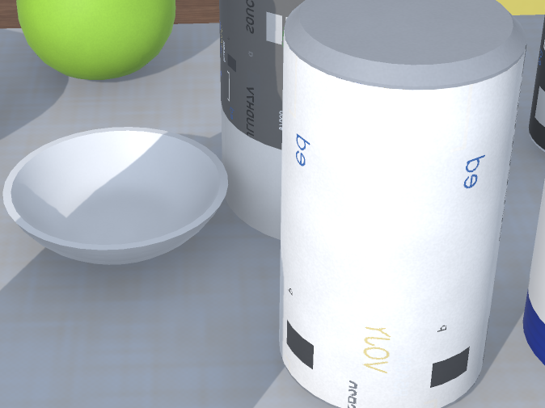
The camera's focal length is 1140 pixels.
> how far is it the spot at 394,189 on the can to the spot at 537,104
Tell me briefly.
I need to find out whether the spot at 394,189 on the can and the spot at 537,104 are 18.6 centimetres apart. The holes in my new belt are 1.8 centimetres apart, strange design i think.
roughly 19.4 centimetres
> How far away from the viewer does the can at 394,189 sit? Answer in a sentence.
I'd say 30.4 centimetres.
